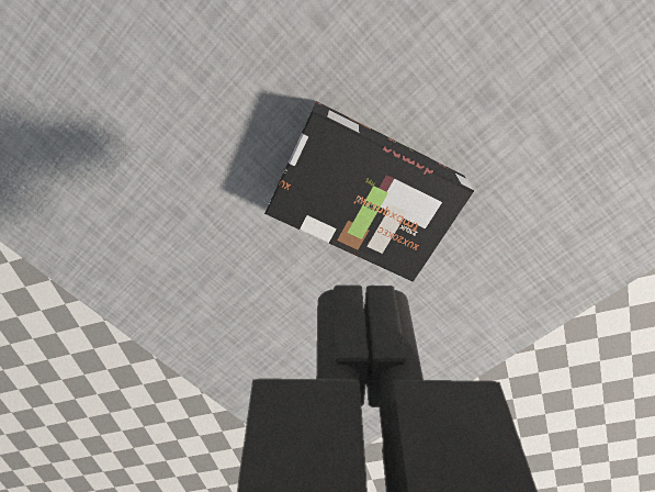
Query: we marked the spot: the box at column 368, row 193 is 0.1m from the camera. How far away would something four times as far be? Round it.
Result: 0.4m
